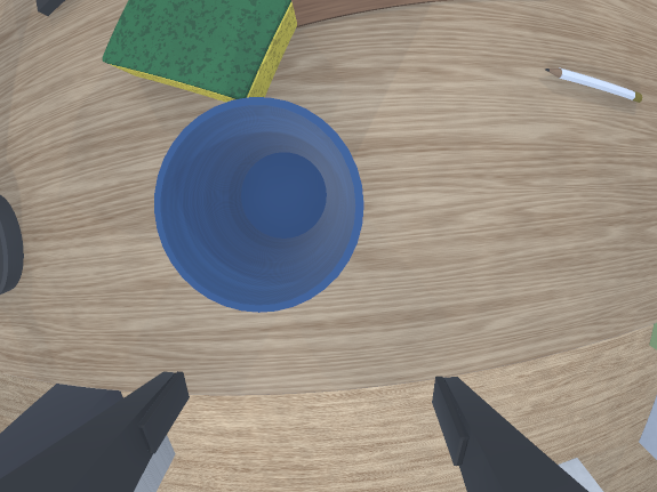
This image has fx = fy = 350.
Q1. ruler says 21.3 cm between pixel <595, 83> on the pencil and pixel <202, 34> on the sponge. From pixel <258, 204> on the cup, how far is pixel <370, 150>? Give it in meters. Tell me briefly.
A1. It comes to 0.062 meters.

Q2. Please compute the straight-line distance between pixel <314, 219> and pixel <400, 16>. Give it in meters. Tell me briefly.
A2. 0.117 meters

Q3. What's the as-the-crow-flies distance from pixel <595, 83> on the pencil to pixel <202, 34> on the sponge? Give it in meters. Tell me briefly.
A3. From what you told me, 0.213 meters.

